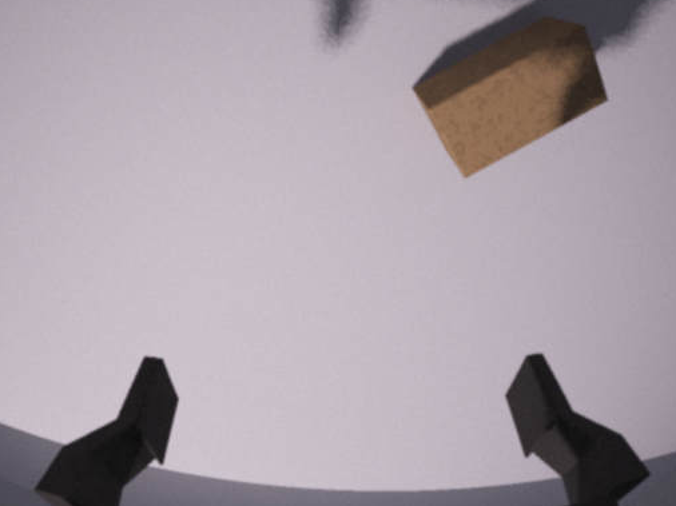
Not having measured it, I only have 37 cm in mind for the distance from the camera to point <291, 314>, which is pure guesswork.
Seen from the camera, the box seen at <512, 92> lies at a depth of 16 cm.
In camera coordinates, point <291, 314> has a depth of 29 cm.
